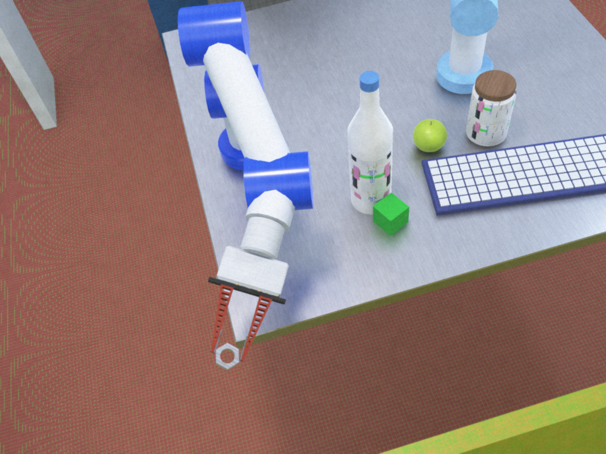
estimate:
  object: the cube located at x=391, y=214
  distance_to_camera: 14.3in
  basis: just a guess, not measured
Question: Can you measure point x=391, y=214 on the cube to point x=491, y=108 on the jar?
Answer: The distance from point x=391, y=214 on the cube to point x=491, y=108 on the jar is 11in.

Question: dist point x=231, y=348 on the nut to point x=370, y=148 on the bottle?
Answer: As the crow flies, point x=231, y=348 on the nut to point x=370, y=148 on the bottle is 15.7in.

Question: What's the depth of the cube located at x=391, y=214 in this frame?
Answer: The cube located at x=391, y=214 sits 45in from the camera.

